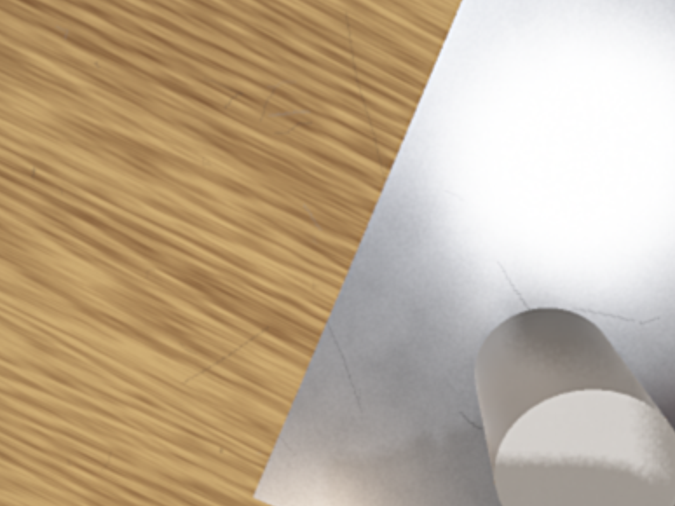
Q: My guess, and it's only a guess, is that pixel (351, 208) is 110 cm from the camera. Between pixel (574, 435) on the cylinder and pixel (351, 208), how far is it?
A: Around 8.6 cm
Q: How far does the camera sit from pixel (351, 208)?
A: Around 20.2 cm
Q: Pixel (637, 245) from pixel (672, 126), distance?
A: Around 3.1 cm
